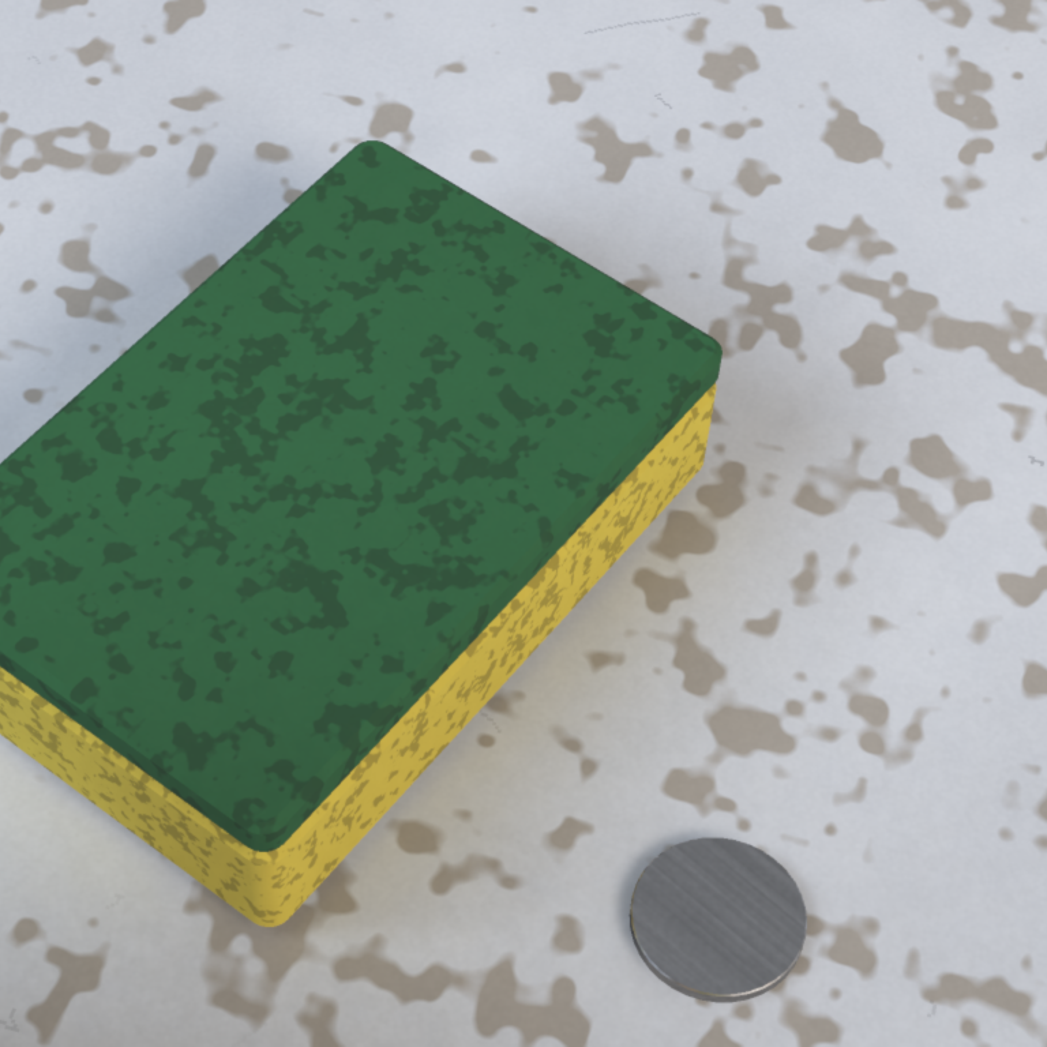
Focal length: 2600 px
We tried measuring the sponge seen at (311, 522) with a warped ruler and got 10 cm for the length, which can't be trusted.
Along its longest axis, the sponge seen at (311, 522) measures 9 cm.
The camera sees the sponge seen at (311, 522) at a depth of 31 cm.
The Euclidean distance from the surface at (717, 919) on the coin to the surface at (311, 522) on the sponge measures 7 cm.
